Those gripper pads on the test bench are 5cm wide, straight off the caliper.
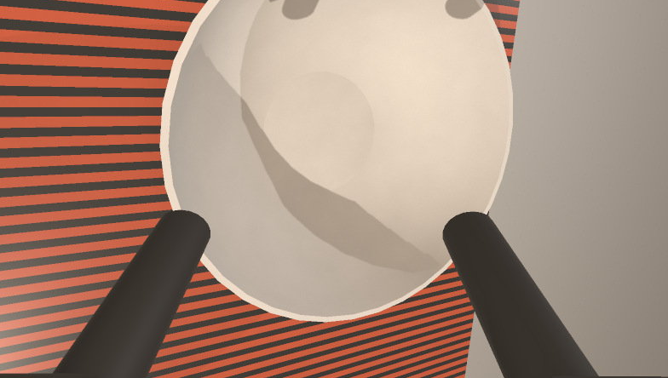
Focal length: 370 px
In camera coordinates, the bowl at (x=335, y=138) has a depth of 24cm.
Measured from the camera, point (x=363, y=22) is 21cm away.
